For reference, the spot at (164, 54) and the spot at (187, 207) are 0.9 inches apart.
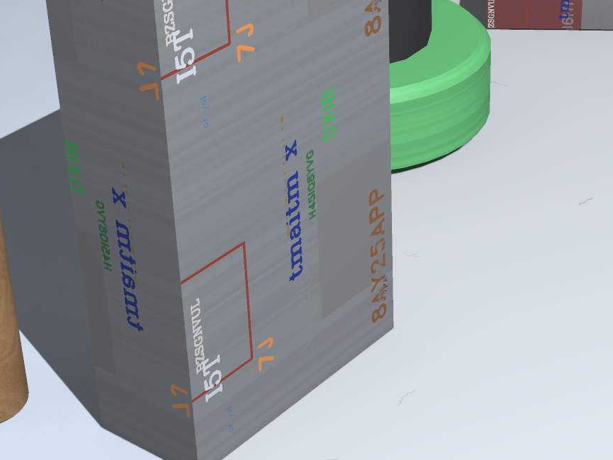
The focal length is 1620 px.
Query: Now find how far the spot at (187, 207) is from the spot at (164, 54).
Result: 0.9 inches
